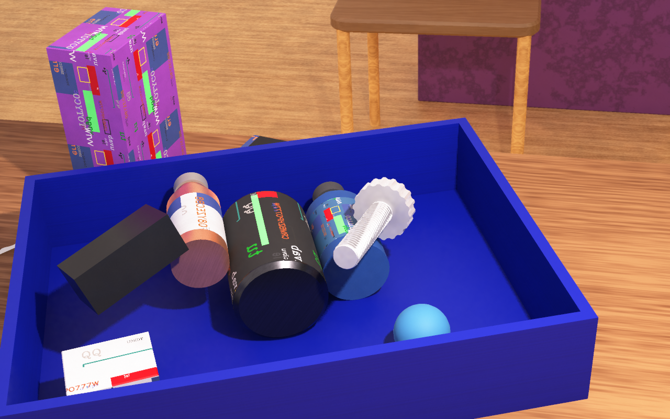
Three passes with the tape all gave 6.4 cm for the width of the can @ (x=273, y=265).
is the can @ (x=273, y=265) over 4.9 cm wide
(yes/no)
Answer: yes
